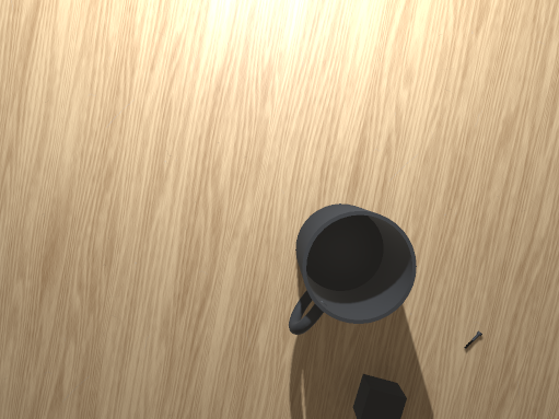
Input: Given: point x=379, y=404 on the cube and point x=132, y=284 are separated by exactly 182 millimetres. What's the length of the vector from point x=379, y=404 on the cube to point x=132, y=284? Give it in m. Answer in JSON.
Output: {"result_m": 0.182}
